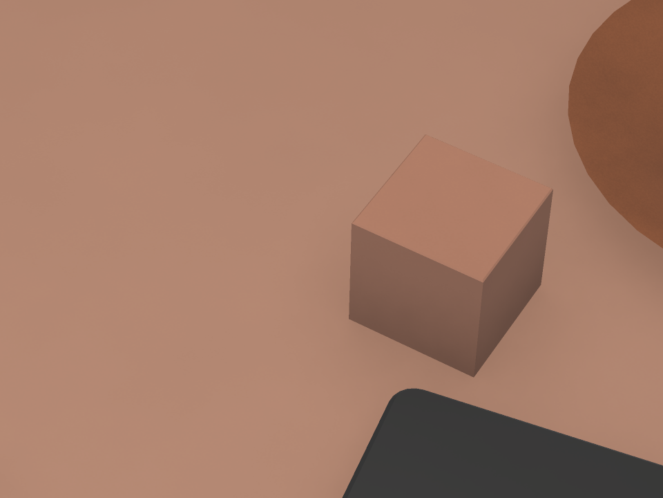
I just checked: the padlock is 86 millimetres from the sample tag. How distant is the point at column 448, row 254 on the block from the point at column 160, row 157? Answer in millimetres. 149
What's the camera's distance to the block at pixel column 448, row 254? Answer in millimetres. 702
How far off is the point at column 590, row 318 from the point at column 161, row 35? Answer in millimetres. 219
